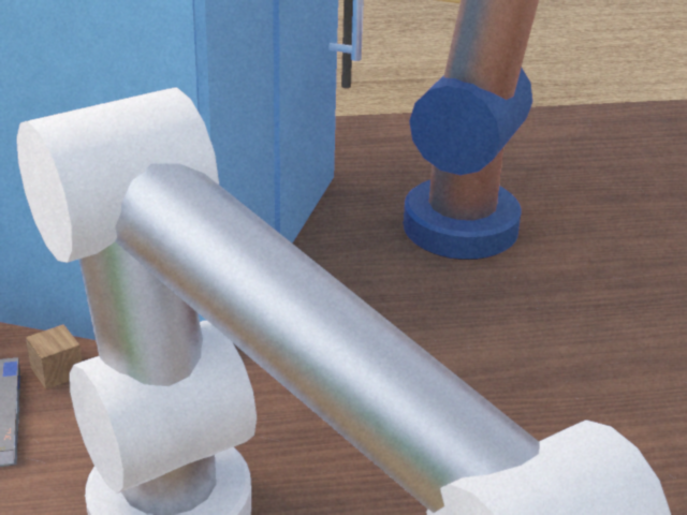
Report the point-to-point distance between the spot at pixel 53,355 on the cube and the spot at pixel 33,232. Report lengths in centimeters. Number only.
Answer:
11.3
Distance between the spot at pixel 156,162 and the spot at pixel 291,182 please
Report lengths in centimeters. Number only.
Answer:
44.2
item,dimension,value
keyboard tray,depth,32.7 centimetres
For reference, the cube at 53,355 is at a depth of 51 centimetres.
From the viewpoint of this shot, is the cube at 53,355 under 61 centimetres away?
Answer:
Yes.
